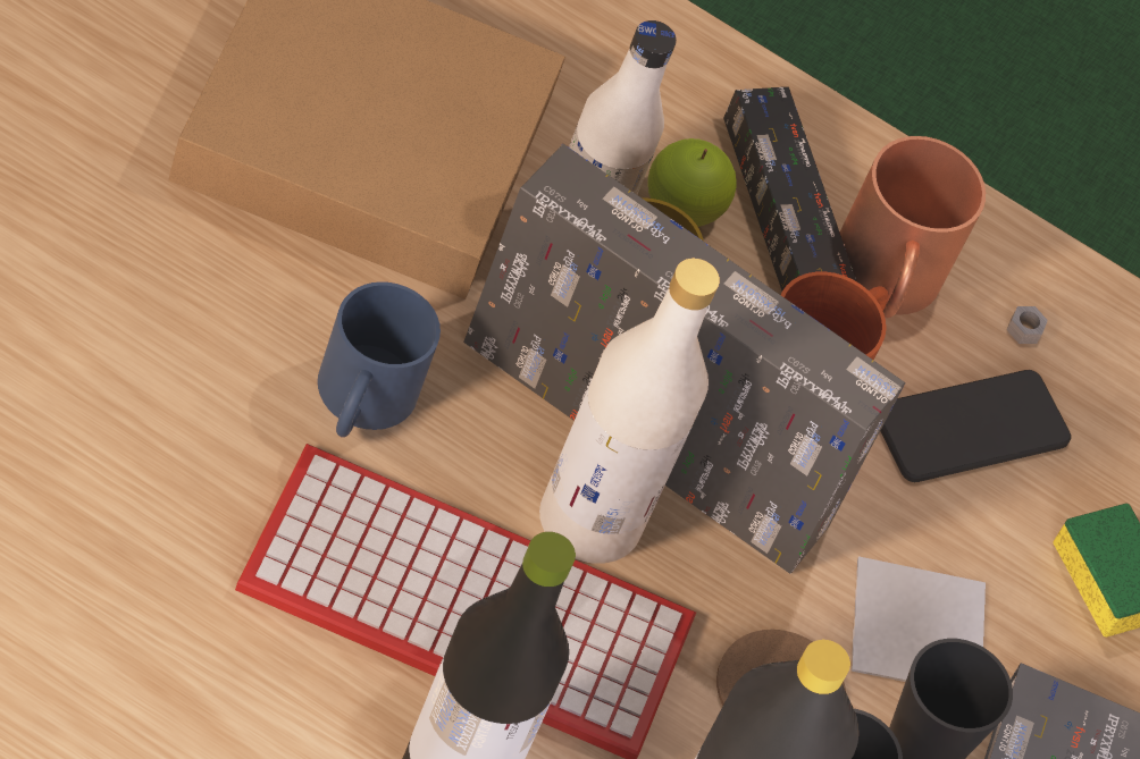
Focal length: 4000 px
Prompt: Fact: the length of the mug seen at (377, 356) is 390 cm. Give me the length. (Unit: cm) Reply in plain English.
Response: That 390 cm doesn't fit this picture. I'd estimate 11 cm.

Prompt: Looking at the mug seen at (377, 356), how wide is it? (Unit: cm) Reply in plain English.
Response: It measures about 7 cm.

